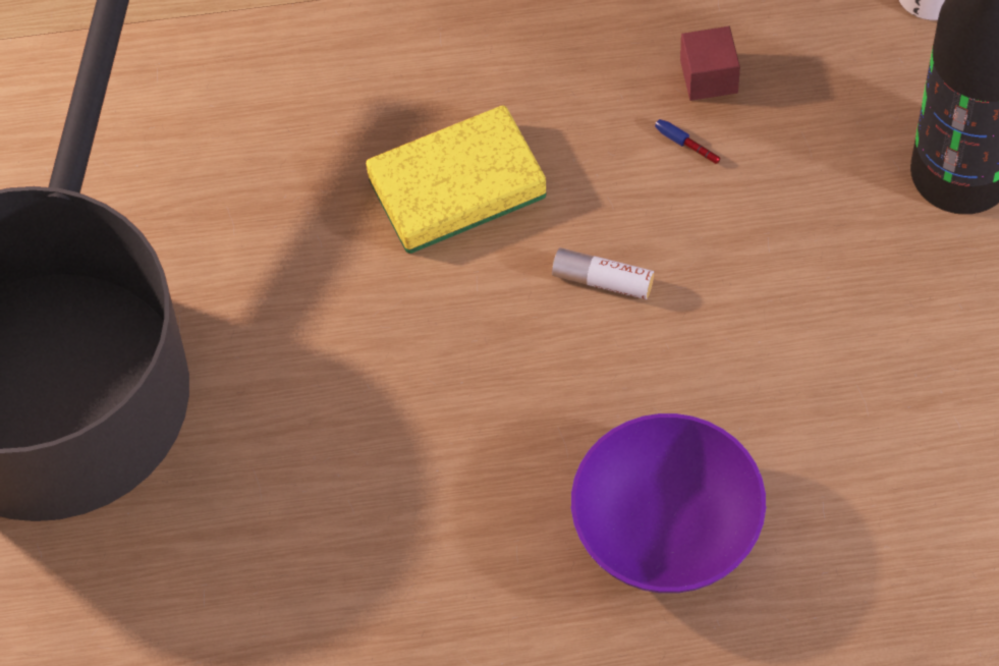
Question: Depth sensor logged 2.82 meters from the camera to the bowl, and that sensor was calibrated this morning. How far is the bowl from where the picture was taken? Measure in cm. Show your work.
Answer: Depth ≈ 282.0 cm (given)
Answer: 282.0 cm
